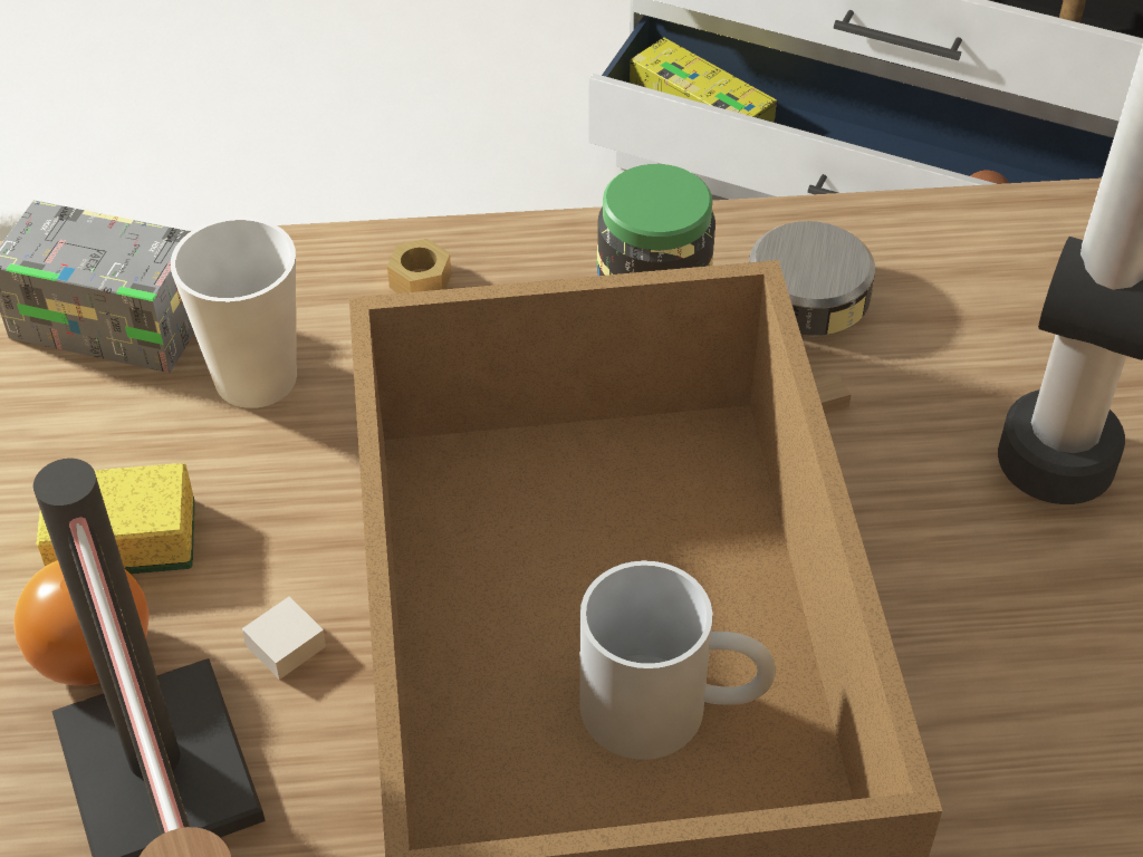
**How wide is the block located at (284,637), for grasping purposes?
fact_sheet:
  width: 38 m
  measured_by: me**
Roughly 38 millimeters. The 38 m figure must have the wrong number or unit.

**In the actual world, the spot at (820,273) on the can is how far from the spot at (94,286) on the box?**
~476 millimeters.

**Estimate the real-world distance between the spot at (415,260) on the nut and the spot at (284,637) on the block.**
~330 millimeters.

